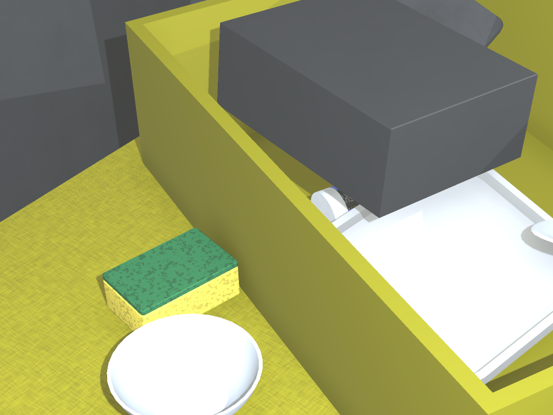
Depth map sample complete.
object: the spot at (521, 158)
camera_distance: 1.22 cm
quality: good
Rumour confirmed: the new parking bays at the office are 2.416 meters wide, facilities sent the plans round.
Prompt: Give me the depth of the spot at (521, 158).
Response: About 1.22 meters, going by the photo. Is 1.22 cm a typo?

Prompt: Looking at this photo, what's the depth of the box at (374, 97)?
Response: around 0.988 meters

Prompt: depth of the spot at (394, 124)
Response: around 0.951 meters

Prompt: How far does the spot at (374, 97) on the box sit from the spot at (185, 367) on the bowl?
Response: around 0.283 meters

